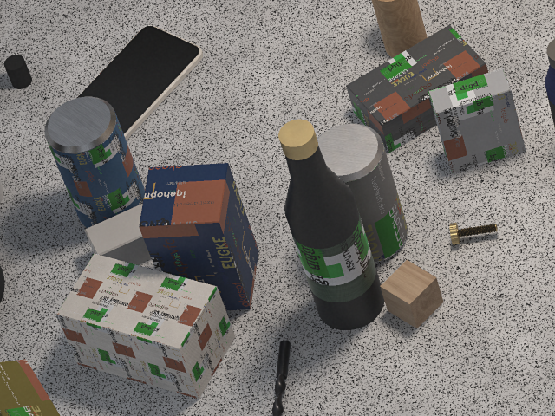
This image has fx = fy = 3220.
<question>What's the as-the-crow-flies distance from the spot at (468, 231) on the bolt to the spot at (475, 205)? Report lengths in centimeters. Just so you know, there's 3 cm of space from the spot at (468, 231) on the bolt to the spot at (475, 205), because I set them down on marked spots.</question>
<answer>3</answer>
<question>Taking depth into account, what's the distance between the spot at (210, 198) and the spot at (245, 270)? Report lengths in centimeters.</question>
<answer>7</answer>
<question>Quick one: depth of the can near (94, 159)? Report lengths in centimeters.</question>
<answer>212</answer>
